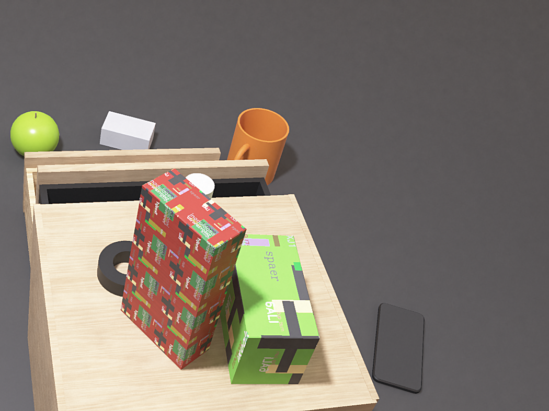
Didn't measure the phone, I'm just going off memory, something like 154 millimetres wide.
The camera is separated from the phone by 1184 millimetres.
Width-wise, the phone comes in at 70 millimetres.
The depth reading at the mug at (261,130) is 1401 millimetres.
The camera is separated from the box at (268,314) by 768 millimetres.
